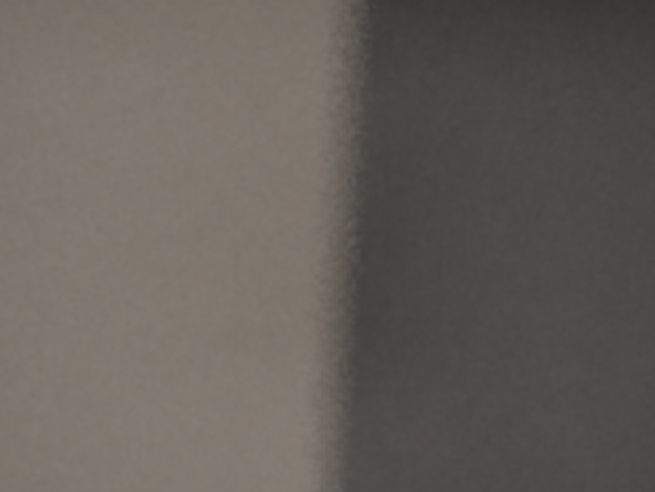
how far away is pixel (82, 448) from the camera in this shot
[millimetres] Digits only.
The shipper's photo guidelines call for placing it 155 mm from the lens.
165

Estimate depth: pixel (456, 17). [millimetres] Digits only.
151

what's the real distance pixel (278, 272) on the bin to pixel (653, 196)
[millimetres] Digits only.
68

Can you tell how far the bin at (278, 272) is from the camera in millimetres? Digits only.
159

